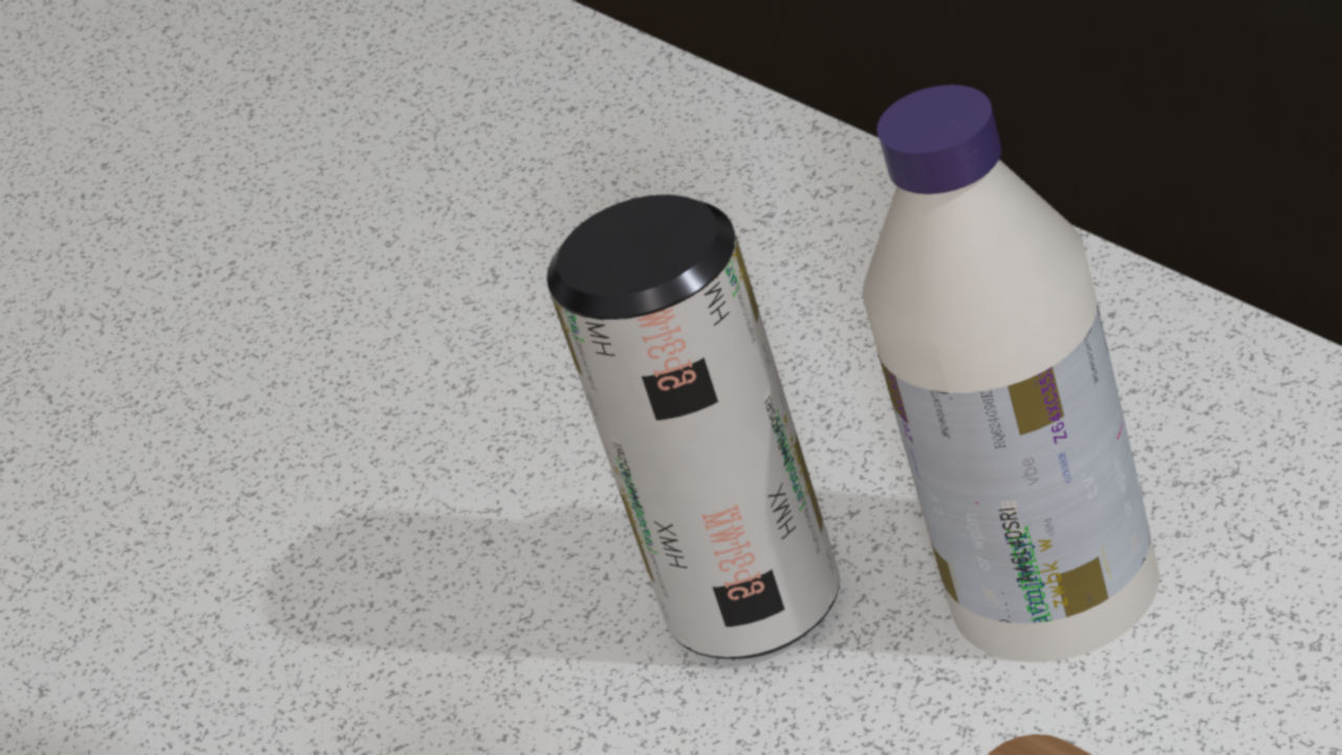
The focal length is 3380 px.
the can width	5.2cm
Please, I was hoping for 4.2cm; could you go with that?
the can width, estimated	5.2cm
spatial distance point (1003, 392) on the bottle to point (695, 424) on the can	8.8cm
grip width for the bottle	5.9cm
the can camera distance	91.9cm
